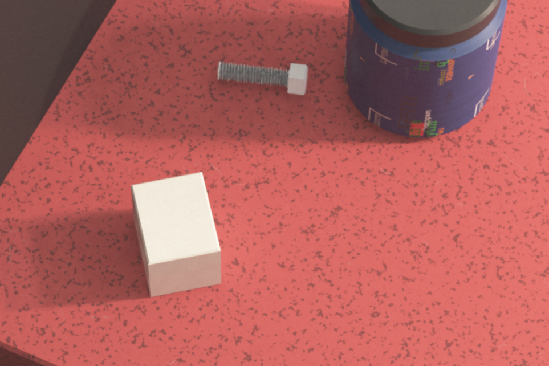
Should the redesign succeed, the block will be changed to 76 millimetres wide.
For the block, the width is 38 millimetres.
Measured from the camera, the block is 1081 millimetres away.
